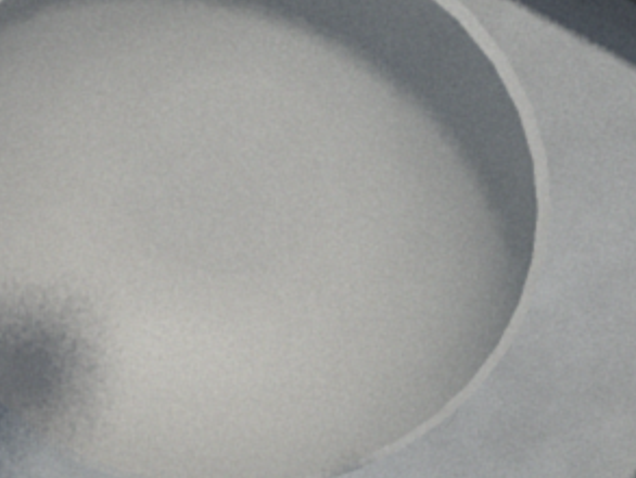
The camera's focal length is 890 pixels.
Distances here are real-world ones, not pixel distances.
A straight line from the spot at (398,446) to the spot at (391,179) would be 2.8 inches long.
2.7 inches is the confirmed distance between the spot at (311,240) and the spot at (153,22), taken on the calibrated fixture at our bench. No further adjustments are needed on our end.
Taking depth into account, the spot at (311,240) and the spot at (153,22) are 2.7 inches apart.
